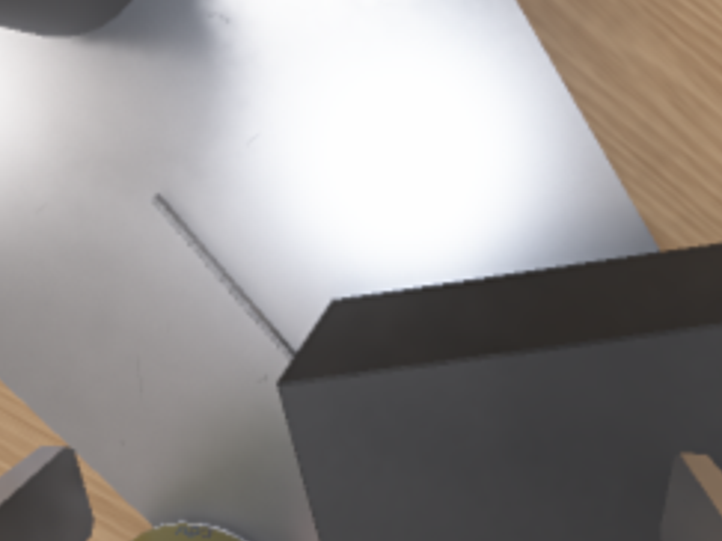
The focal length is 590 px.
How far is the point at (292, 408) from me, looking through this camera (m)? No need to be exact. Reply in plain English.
The depth of the point at (292, 408) is 0.13 meters.
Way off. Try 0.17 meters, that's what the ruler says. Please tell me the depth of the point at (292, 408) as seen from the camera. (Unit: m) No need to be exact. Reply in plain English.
In camera coordinates, the point at (292, 408) has a depth of 0.17 meters.
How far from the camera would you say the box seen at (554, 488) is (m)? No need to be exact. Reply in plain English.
Relative to the camera, the box seen at (554, 488) sits at a depth of 0.16 meters.
